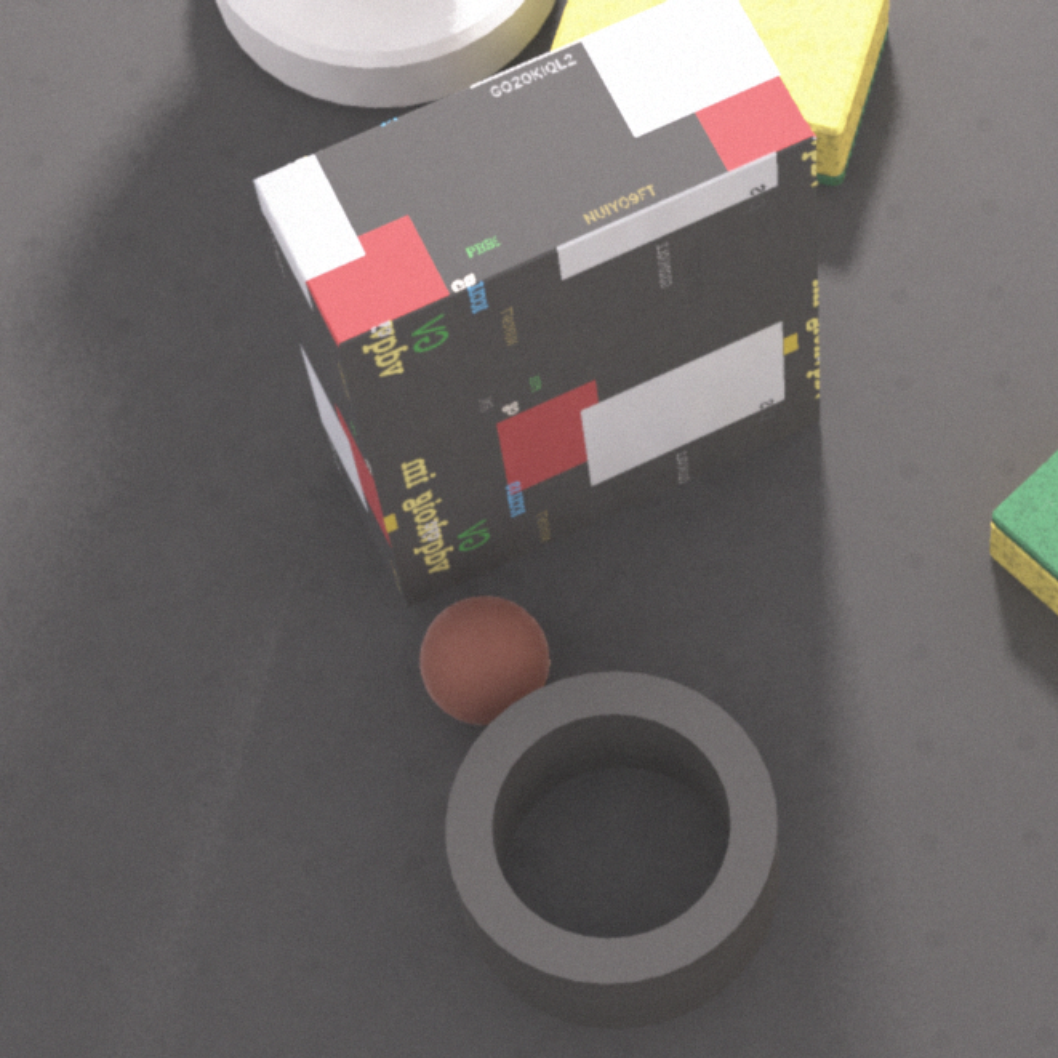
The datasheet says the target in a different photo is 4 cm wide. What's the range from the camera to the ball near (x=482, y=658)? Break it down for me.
Actual size ≈ 4.1 cm
Edges: (430, 692), (533, 620)
Size in pixels = √((533 - 430)² + (692 - 620)²) = 126 px
Focal length ≈ 3830 px
Distance from the camera = focal length · actual size / size in pixels = 3830 · 4.1 / 126 = 124.6 cm
